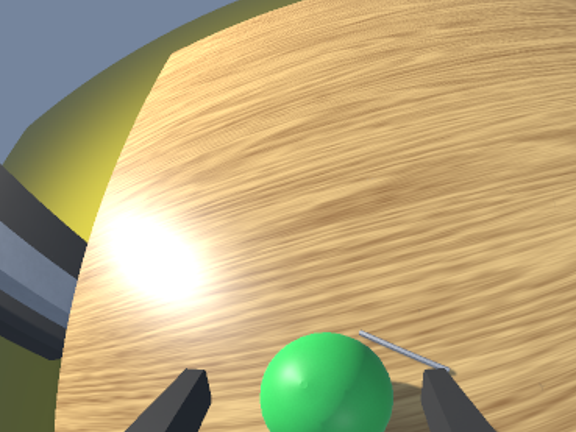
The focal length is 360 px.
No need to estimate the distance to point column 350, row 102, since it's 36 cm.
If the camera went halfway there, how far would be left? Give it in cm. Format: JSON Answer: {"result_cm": 18}
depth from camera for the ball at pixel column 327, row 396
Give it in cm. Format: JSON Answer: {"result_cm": 13.1}
